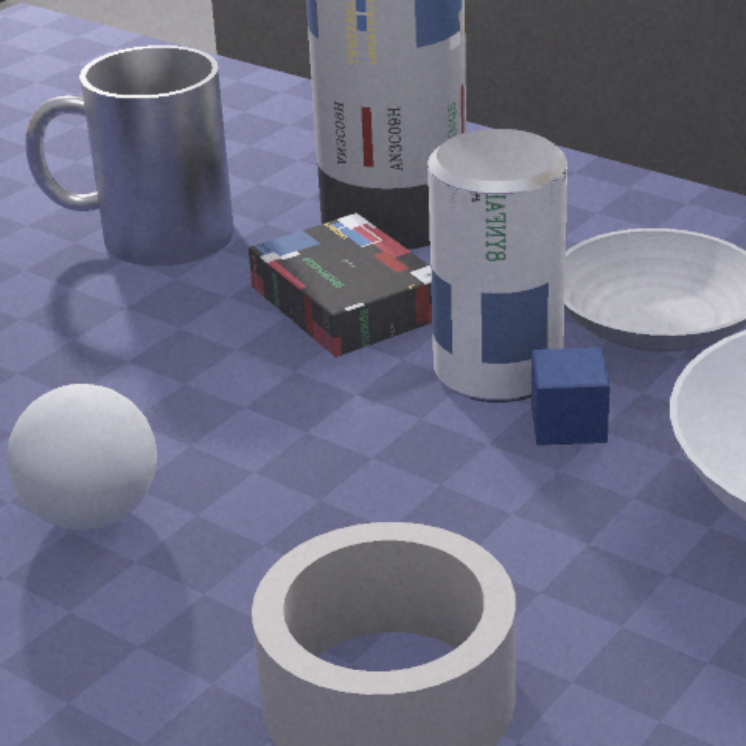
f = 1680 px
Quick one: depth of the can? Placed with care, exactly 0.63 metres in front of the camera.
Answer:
0.63 metres
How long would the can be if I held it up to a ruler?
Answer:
0.106 metres
